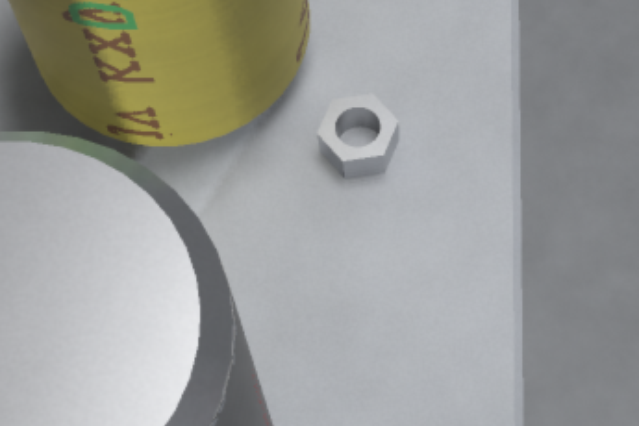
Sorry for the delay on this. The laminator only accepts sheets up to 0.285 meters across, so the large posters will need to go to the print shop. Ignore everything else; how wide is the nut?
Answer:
approx. 0.018 meters
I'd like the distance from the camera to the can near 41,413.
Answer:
approx. 0.217 meters
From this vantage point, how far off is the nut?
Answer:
approx. 0.366 meters
